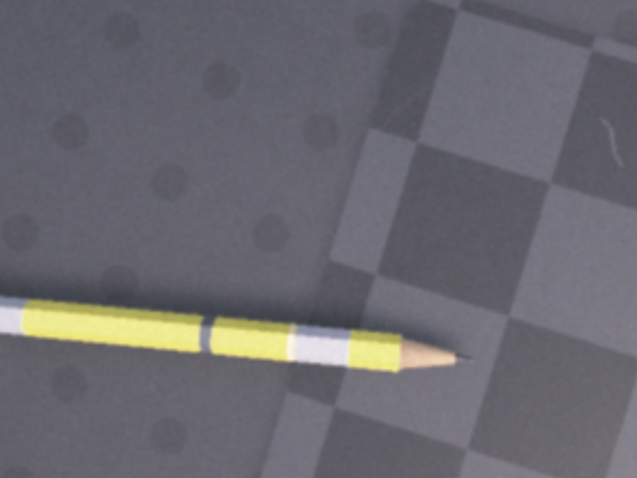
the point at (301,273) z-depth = 24.5 centimetres
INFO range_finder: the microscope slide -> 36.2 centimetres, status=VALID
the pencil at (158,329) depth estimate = 24.1 centimetres
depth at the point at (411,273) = 24.2 centimetres
